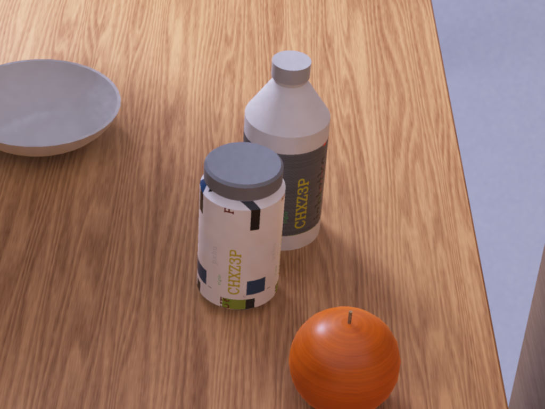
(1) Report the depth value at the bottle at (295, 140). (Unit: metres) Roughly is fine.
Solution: 1.05 m
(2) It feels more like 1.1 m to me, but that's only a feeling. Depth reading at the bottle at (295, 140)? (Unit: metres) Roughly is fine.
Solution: 1.05 m
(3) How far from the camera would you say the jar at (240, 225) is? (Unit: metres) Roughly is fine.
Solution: 0.99 m
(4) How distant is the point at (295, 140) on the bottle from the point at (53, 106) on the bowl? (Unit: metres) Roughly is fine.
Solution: 0.3 m
